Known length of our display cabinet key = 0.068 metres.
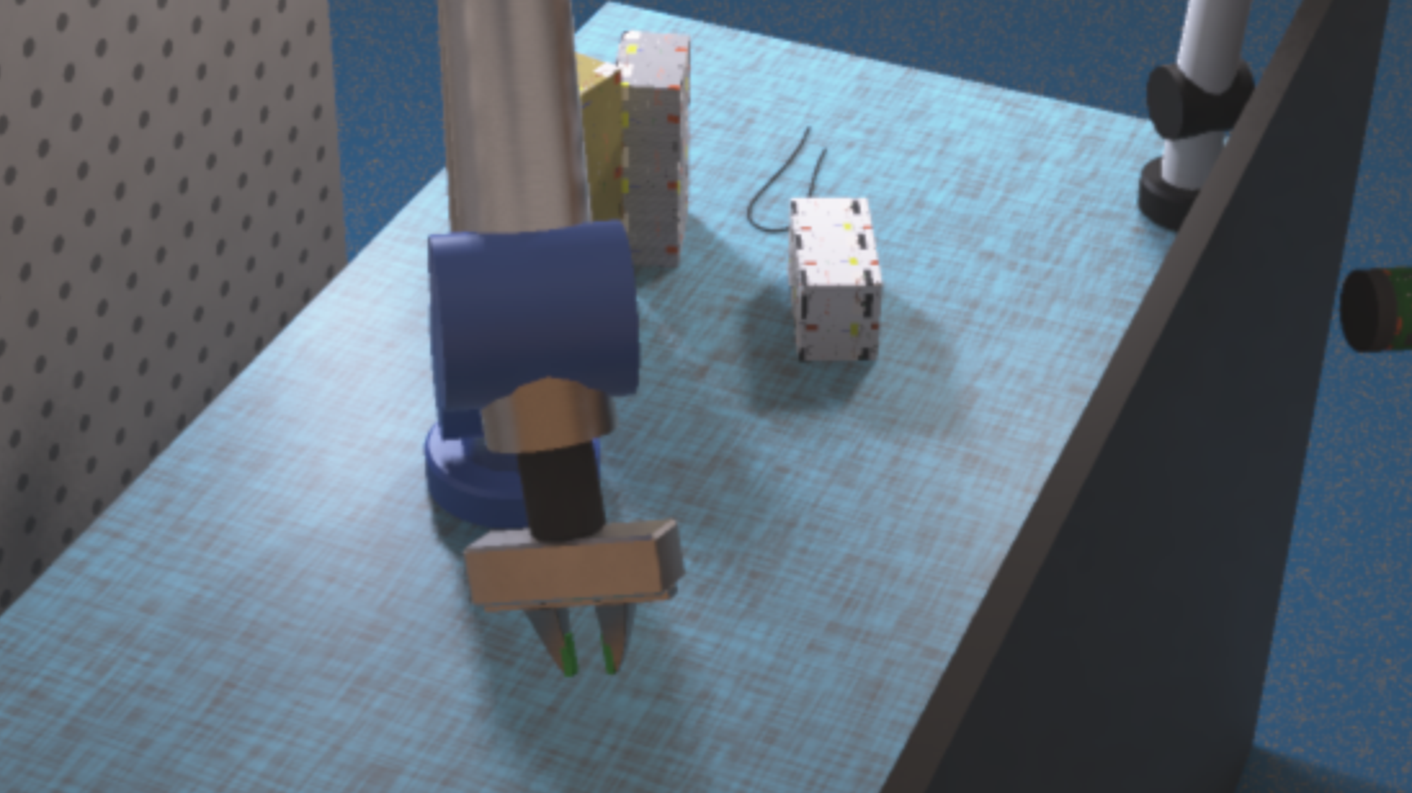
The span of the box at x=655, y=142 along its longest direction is 0.19 metres.
